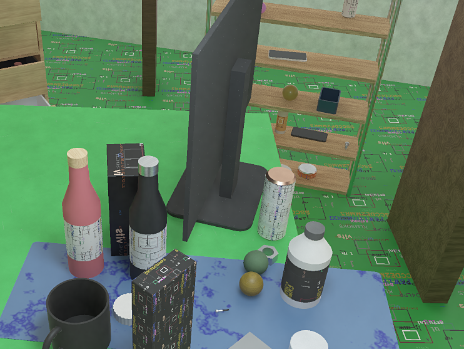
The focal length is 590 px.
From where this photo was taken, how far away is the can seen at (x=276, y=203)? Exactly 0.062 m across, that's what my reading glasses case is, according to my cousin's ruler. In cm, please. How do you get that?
Real span ~ 5.1 cm
Edge pixels: (261, 201), (290, 206)
Span in the image = sqrt((290 - 261)**2 + (206 - 201)**2) = 29 px
Depth = focal length * real span / span in the image = 590 * 5.1 / 29 = 103.8 cm
